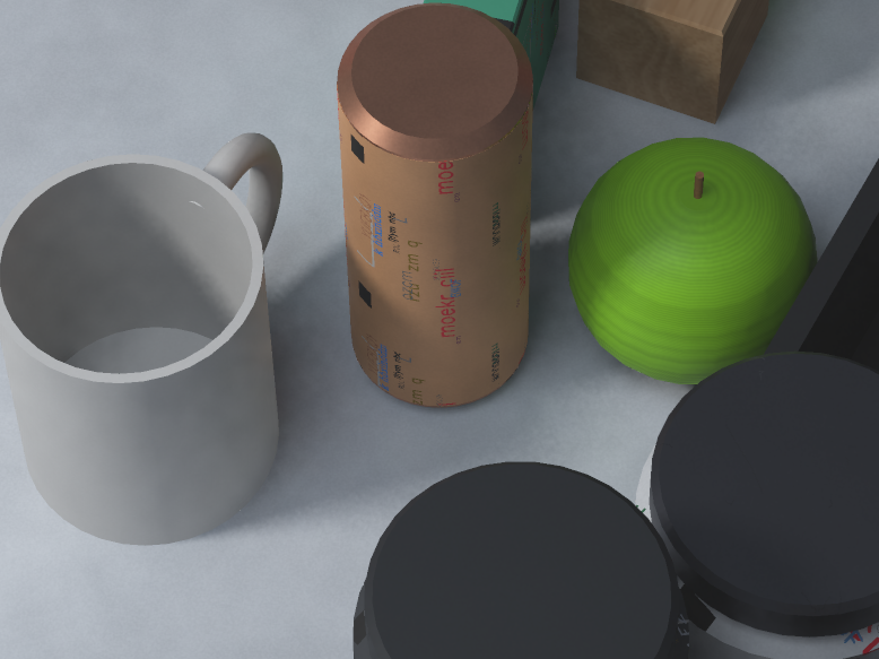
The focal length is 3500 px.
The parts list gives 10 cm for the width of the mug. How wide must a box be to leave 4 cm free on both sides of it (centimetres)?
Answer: 18 cm.
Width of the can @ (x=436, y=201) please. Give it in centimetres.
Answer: 6.8 cm.
